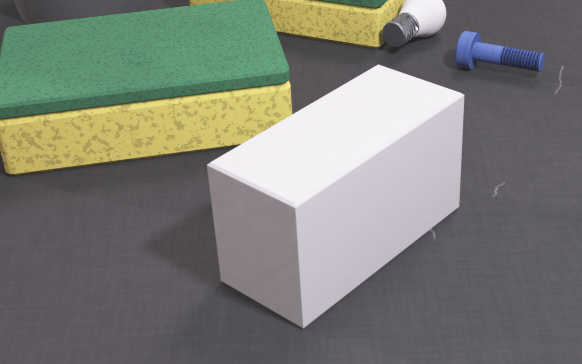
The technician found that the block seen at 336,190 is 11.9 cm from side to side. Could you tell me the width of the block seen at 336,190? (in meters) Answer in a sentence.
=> The width across the block seen at 336,190 works out to 0.119 m.
